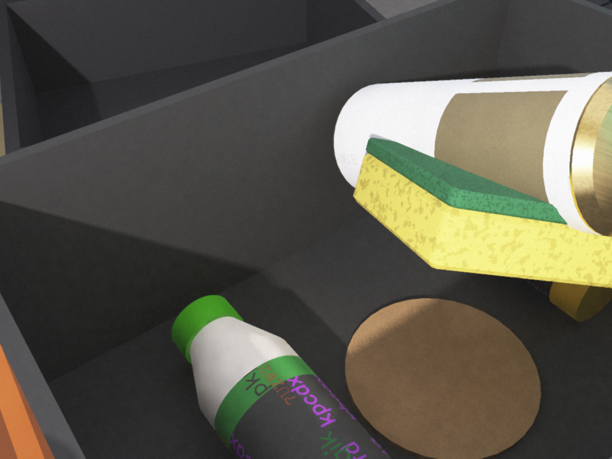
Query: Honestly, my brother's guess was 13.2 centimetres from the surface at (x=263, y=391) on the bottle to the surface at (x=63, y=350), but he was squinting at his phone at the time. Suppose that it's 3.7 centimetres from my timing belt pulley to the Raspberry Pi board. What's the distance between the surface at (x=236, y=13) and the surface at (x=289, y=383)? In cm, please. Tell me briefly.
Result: Roughly 35.2 centimetres.
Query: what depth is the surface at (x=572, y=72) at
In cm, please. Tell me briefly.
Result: Roughly 33.3 centimetres.
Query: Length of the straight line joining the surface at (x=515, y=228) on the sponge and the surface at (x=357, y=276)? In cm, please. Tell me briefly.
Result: Estimated: 14.4 centimetres.
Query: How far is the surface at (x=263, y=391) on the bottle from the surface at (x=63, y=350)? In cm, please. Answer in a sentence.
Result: I get 10.6 centimetres.
